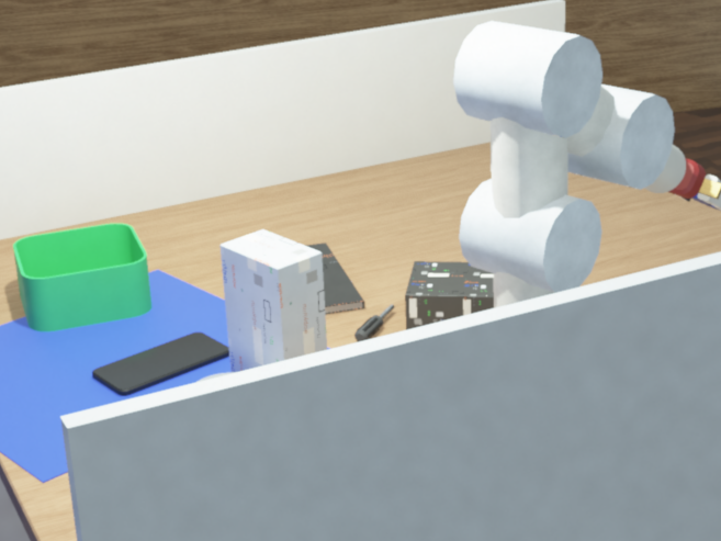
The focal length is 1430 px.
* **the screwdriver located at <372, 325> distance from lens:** 171 centimetres
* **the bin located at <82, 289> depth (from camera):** 175 centimetres
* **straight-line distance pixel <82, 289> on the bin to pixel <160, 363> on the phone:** 17 centimetres
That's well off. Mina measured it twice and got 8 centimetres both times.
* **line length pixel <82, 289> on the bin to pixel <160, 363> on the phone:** 8 centimetres
